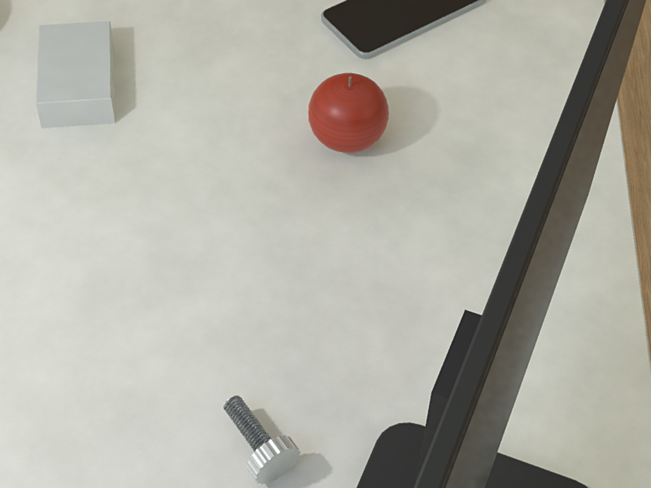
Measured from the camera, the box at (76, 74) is 109.4cm away.
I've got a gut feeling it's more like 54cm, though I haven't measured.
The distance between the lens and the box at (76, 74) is 109.4cm.
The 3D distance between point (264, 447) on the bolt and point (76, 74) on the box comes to 42.1cm.
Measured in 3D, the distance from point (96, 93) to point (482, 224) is 36.1cm.
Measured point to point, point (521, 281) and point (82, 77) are 73.9cm apart.
